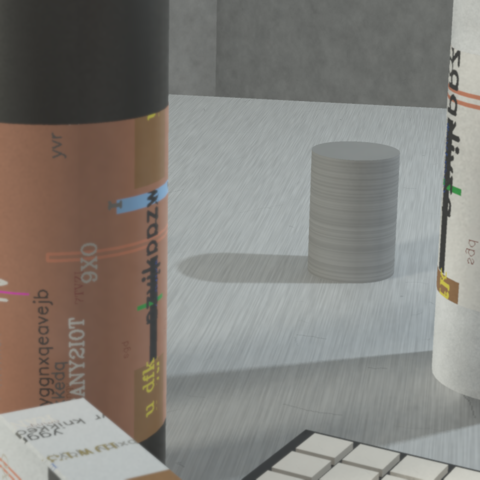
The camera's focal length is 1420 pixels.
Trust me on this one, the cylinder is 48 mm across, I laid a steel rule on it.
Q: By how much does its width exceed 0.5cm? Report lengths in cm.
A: 4.3
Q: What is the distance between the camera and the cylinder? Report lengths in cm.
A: 76.9
